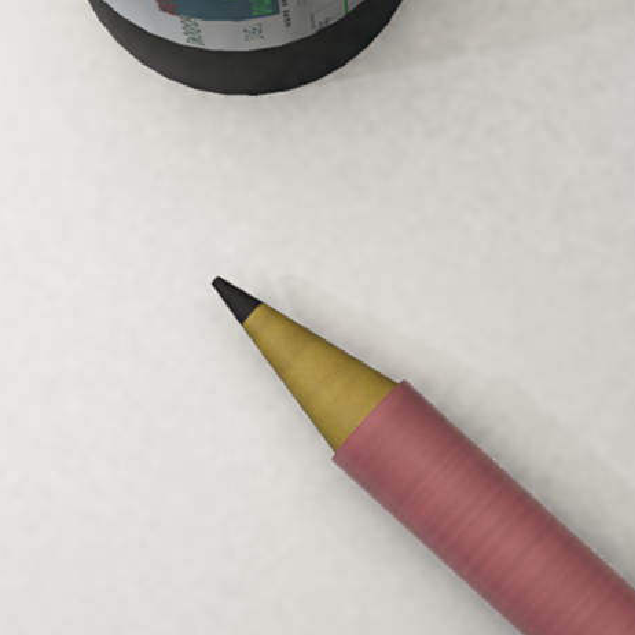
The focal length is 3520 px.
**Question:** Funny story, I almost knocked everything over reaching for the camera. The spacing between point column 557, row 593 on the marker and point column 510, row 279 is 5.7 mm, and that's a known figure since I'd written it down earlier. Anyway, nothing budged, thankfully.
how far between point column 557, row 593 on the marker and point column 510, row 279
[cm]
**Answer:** It looks closer to 5.7 cm, so I'd double-check that 5.7 mm.

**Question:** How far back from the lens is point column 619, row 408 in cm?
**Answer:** about 59 cm

